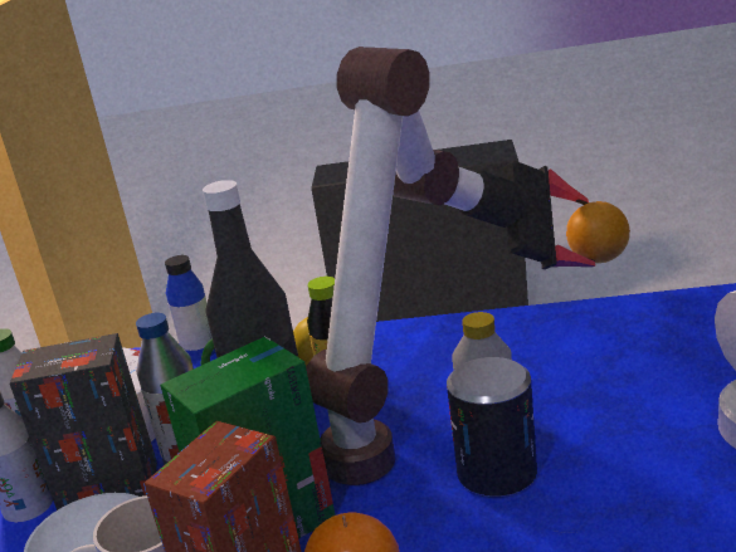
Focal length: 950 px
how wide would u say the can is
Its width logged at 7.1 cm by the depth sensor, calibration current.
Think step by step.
True size ≈ 7.1 cm (given)
So the width is 7.1 cm.
